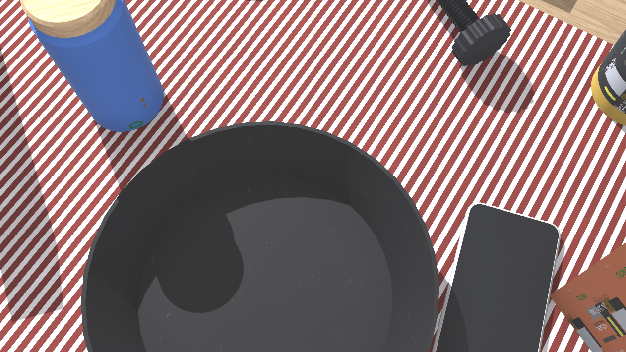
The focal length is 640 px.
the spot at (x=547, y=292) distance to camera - 0.46 m.
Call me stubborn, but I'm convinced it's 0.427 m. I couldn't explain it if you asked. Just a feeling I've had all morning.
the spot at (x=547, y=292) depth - 0.46 m.
